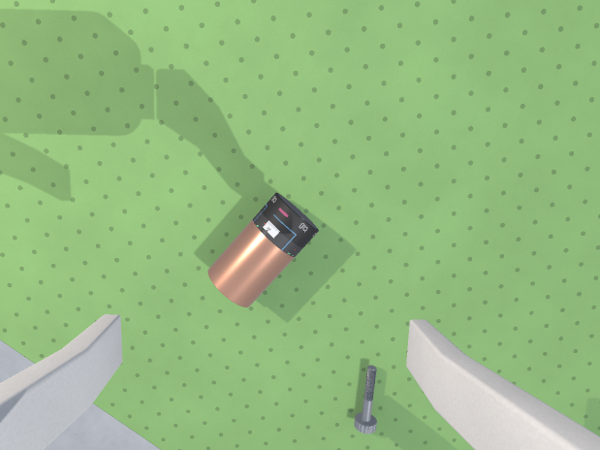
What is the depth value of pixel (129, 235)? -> 252mm
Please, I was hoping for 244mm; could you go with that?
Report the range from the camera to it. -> 252mm
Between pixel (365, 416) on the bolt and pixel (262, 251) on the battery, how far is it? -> 138mm
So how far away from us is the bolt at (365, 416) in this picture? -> 278mm
